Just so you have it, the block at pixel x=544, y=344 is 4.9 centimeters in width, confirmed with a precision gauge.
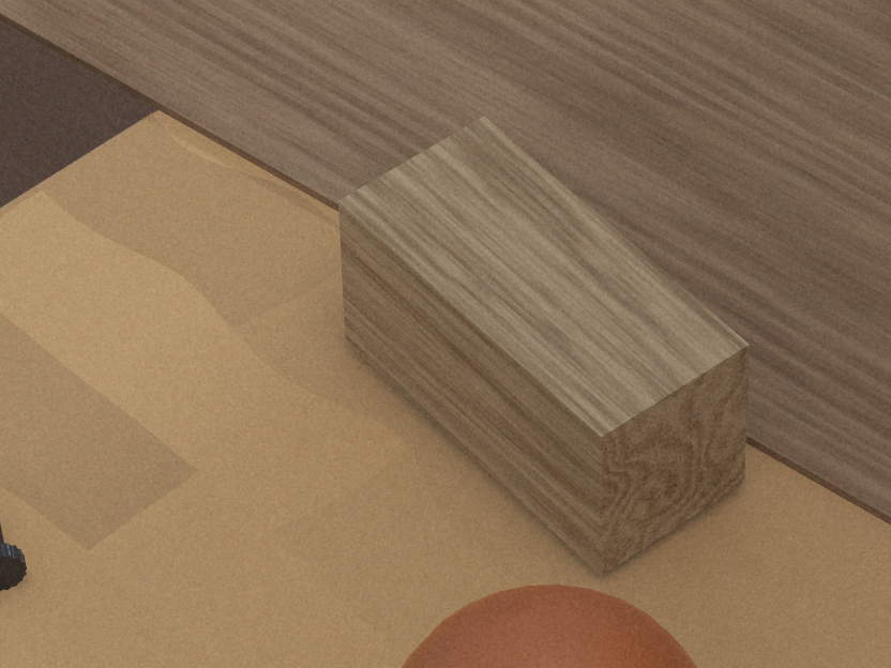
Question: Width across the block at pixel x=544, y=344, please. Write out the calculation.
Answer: True size = 4.9 cm, as given
No estimate is needed, so the answer is 4.9 cm.
